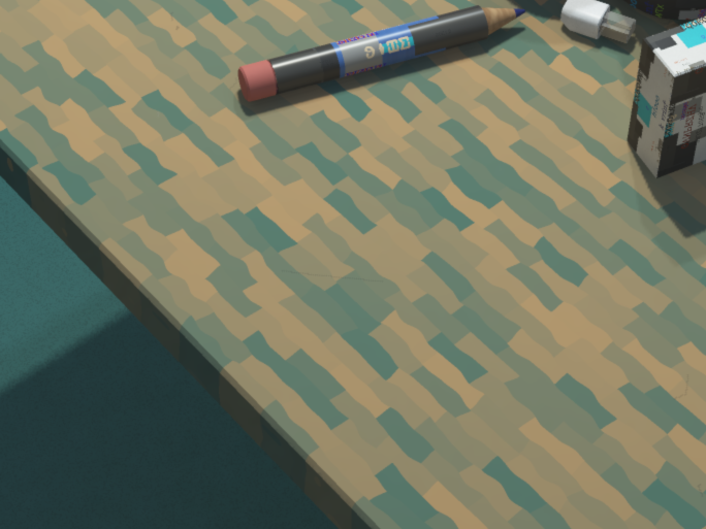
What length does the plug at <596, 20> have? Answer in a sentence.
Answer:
I'd put the plug at <596, 20> at 3.7 centimetres.
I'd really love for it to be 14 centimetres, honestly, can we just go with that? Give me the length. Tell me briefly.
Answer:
Looks like 3.7 centimetres.
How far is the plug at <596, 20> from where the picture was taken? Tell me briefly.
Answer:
About 98.1 centimetres from the camera.
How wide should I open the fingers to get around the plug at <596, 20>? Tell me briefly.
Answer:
1.8 centimetres, roughly.
